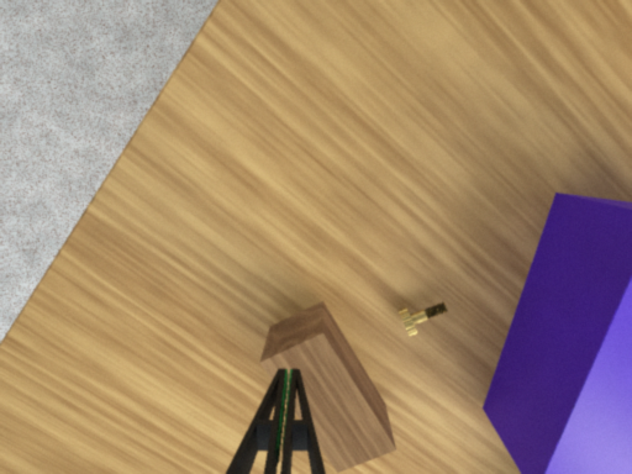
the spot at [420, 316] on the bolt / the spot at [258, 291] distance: 0.087 m
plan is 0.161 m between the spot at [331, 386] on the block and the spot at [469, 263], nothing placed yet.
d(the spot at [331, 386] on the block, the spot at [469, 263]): 0.095 m
